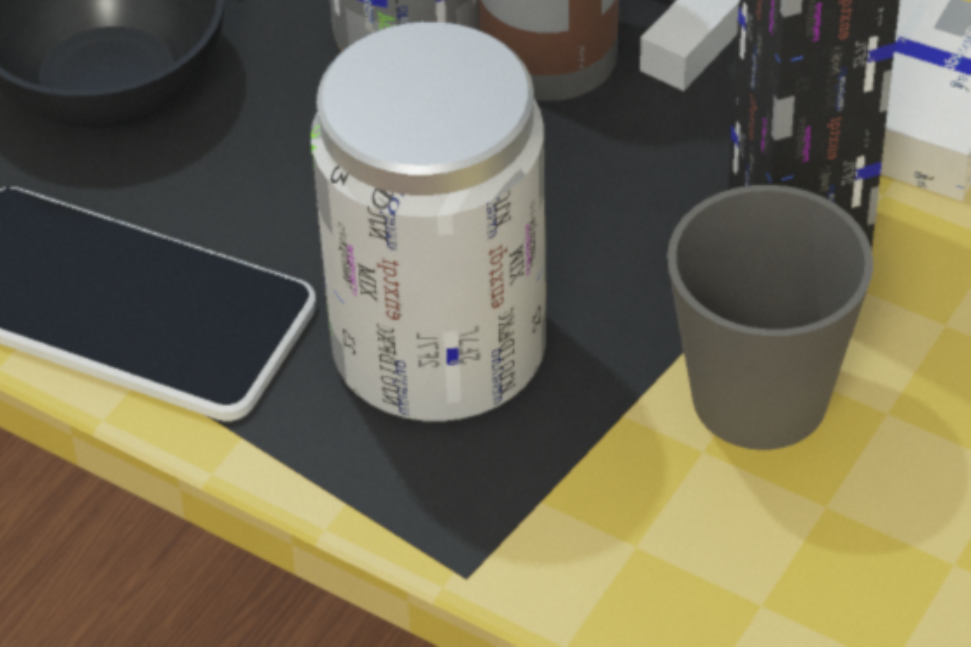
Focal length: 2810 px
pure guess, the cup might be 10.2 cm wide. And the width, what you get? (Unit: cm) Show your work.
Distance from the camera: about 101.2 cm
Edge pixels: (677, 317), (858, 317)
Size in the image = 858 - 677 = 181 px
True size = distance from the camera * size in the image / focal length = 101.2 * 181 / 2810 = 6.5 cm
